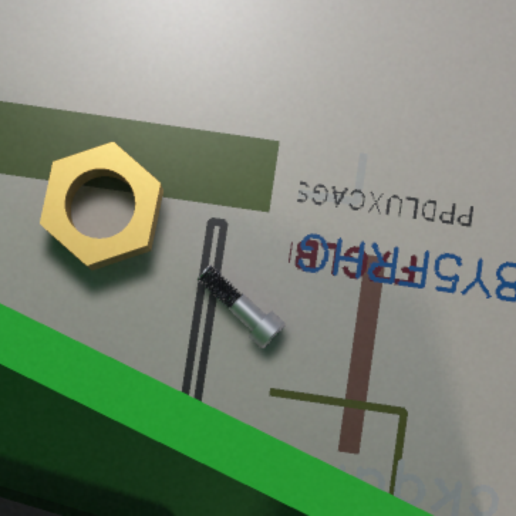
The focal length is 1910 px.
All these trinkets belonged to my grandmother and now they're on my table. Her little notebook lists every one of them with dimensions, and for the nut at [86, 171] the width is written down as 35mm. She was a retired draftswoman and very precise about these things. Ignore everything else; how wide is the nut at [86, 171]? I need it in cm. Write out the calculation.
Physical size = 3.5 cm (from the question)
So the width is 3.5 cm.
